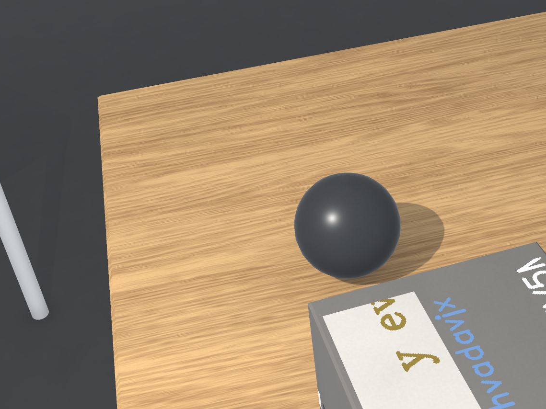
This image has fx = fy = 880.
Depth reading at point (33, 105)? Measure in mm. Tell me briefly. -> Point (33, 105) sits 2008 mm from the camera.
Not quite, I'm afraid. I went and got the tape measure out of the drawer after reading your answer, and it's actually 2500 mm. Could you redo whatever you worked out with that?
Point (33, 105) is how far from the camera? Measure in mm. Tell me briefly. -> The depth of point (33, 105) is 2500 mm.
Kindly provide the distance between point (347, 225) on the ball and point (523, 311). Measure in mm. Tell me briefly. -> A string stretched from point (347, 225) on the ball to point (523, 311) would measure 133 mm.
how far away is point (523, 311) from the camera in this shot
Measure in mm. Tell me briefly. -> Point (523, 311) has a depth from the camera of 293 mm.
